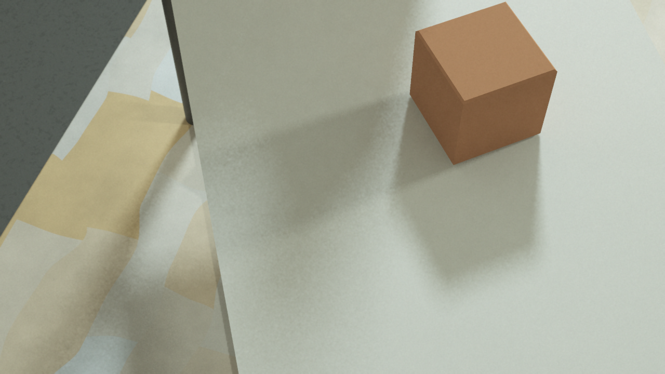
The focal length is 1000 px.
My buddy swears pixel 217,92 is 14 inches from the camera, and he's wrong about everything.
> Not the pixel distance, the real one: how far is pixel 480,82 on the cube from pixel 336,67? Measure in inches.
3.1 inches.
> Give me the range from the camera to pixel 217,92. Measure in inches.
16.6 inches.
